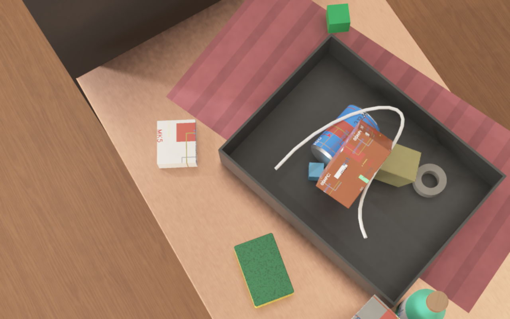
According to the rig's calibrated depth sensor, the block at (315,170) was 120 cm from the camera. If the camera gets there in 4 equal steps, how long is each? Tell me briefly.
It works out to 30 cm.
